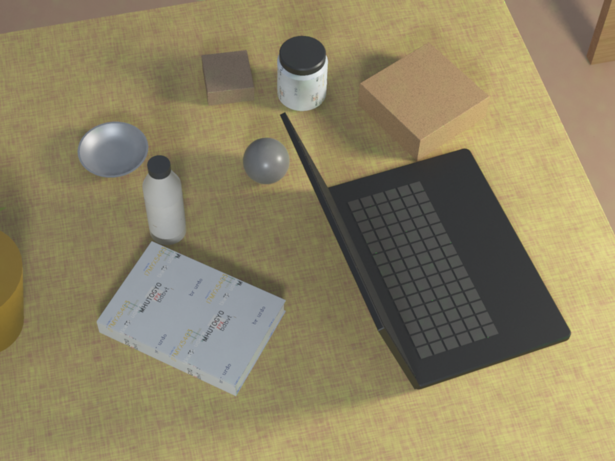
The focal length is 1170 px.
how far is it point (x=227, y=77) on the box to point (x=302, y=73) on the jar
Around 0.13 m.
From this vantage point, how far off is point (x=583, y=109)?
2.9 m from the camera.
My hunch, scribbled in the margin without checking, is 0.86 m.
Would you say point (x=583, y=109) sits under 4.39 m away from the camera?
Yes.
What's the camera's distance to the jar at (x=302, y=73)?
It's 1.69 m away.
